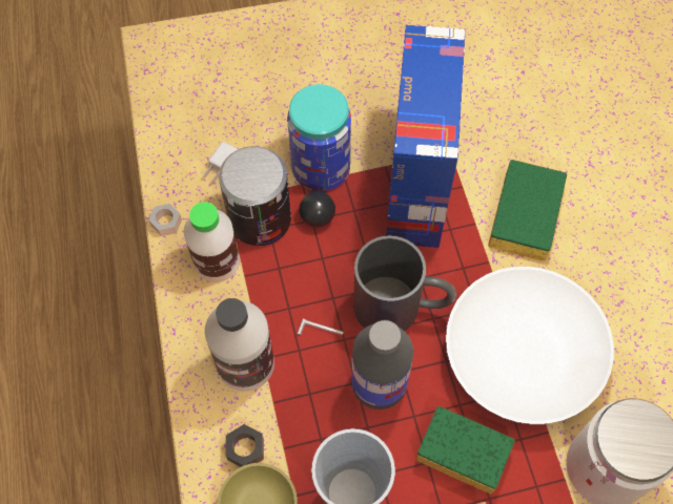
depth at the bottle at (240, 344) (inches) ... 37
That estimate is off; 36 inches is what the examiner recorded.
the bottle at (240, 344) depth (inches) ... 36
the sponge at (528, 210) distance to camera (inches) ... 42
